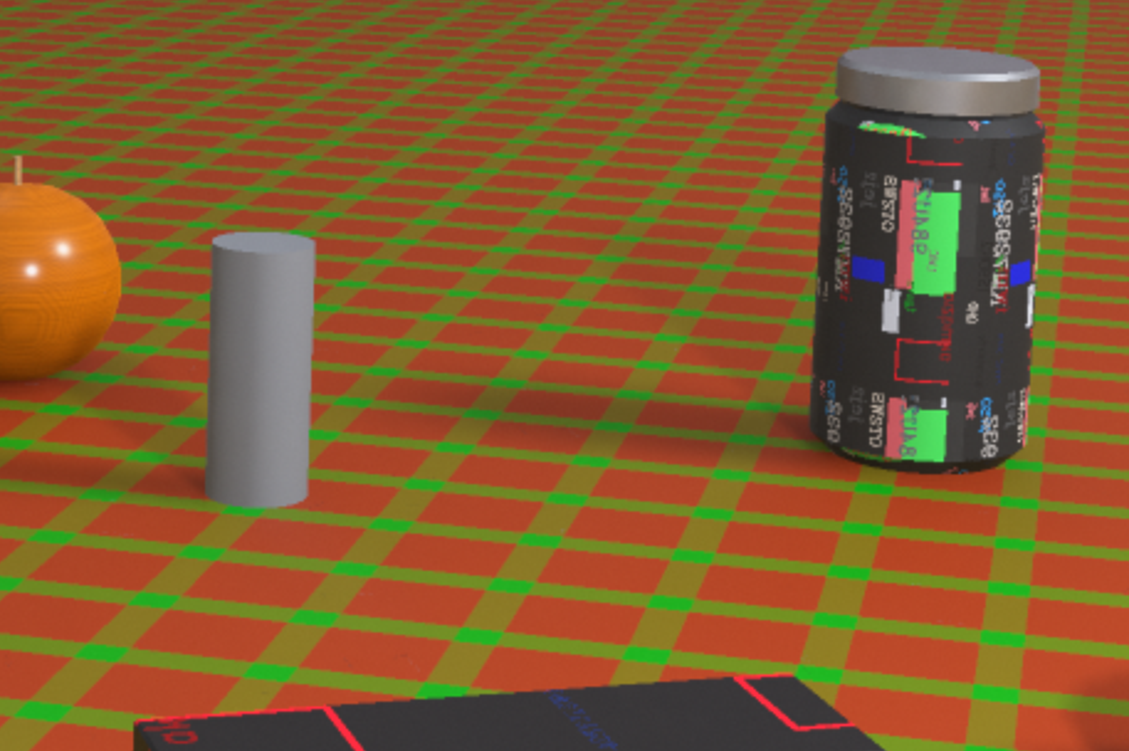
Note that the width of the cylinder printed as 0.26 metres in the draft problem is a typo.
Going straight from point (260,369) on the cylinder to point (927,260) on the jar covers 0.22 metres.
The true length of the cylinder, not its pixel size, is 0.08 metres.
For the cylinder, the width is 0.03 metres.
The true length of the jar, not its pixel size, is 0.14 metres.
